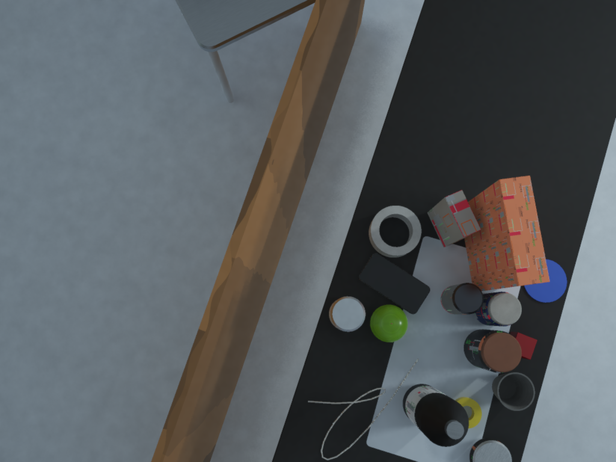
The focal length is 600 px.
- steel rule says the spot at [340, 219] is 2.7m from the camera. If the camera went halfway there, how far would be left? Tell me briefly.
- That would be 1.35m.
